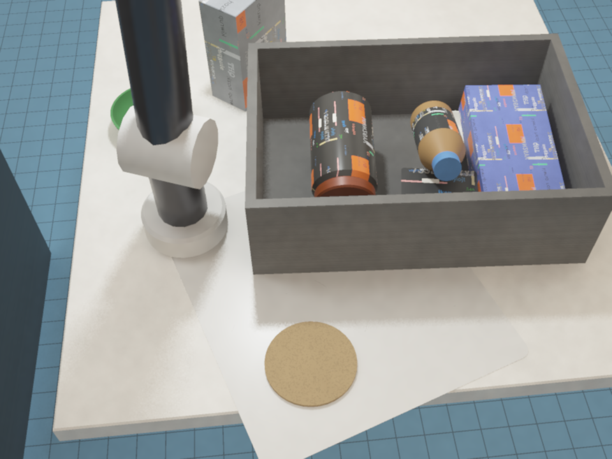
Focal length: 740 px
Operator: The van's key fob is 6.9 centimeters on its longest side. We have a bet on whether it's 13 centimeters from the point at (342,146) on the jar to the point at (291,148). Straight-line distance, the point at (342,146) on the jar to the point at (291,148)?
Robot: About 14.3 centimeters.
